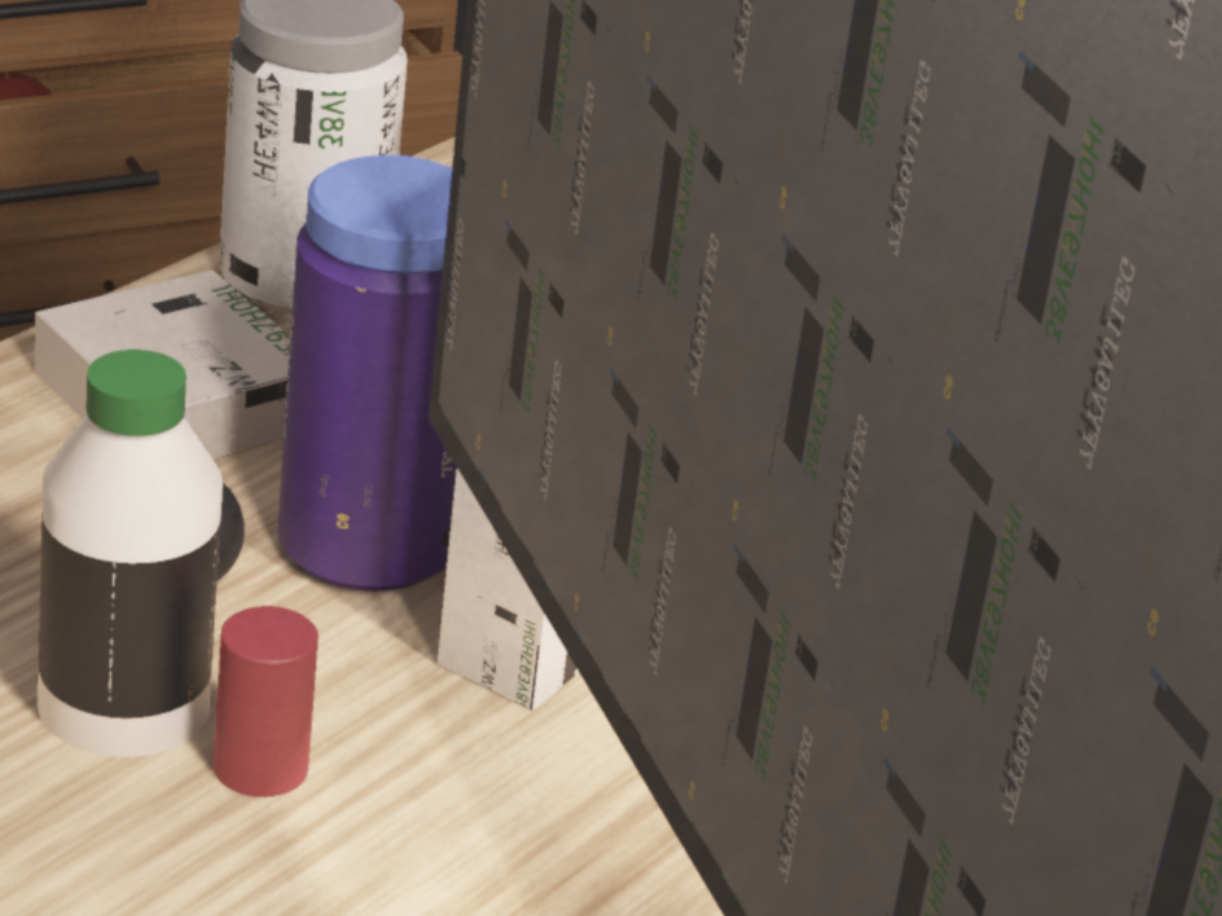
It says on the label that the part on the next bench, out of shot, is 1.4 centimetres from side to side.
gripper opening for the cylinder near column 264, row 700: 2.9 centimetres
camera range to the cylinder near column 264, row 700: 94.1 centimetres
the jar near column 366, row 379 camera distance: 101.5 centimetres
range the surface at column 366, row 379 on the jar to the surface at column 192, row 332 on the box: 15.5 centimetres
